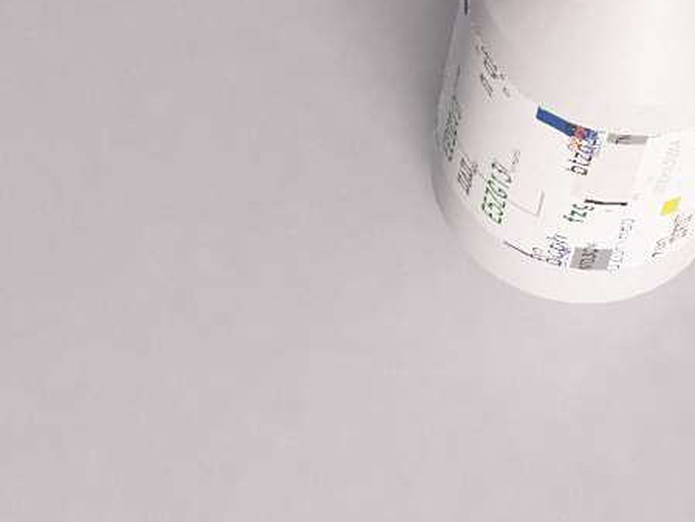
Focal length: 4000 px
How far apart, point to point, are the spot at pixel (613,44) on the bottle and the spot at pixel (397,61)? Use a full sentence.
Measured point to point, the spot at pixel (613,44) on the bottle and the spot at pixel (397,61) are 4.1 in apart.
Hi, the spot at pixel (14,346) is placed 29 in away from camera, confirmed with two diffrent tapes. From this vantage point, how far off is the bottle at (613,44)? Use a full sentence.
The distance from the camera to the bottle at (613,44) is 26.4 in.
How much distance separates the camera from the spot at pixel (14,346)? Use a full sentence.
Along the camera's viewing axis, the spot at pixel (14,346) is 29 in out.
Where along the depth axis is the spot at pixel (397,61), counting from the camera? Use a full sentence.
Seen from the camera, the spot at pixel (397,61) lies at a depth of 30.2 in.
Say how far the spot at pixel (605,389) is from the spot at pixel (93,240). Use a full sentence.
The direct distance between the spot at pixel (605,389) and the spot at pixel (93,240) works out to 3.9 in.
